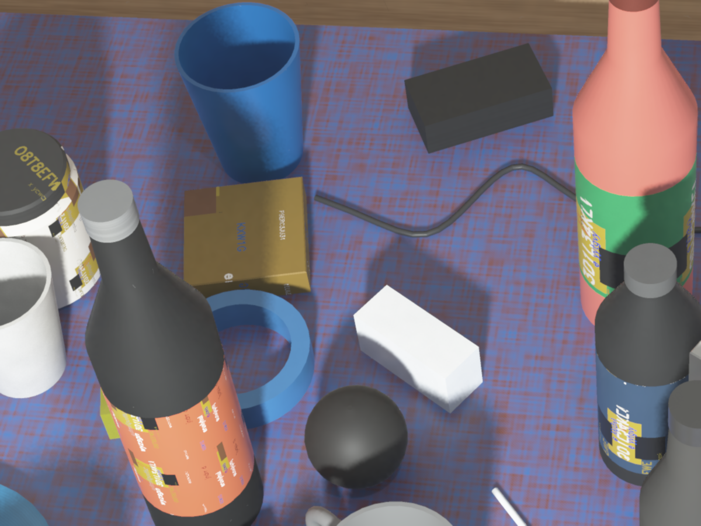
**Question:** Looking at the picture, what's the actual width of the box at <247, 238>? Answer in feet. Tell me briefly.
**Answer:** About 0.3 feet.

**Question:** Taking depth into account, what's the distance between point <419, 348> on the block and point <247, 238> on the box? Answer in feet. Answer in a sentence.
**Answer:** My estimate is 0.6 feet.

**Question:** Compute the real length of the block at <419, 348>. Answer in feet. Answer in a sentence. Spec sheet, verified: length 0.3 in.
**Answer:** About 0.3 feet, going by the photo. Is 0.3 in a typo?

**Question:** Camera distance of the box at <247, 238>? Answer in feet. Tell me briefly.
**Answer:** Estimated at 4.4 feet.

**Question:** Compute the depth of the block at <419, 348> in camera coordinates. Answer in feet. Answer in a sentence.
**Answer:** The camera is 4.1 feet from the block at <419, 348>.

